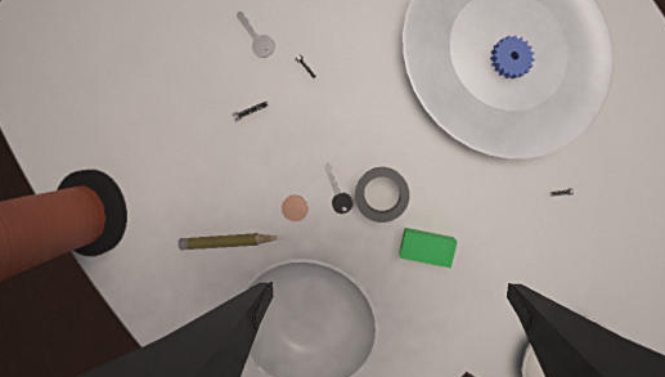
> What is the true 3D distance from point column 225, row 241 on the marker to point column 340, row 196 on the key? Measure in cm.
About 11.5 centimeters.
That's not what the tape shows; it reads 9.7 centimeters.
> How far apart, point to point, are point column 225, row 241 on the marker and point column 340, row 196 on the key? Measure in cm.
9.7 centimeters.
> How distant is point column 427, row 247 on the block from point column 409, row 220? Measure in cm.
About 2.7 centimeters.
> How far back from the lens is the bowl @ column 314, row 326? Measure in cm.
About 35.1 centimeters.
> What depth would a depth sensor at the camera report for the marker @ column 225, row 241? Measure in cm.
About 34.4 centimeters.
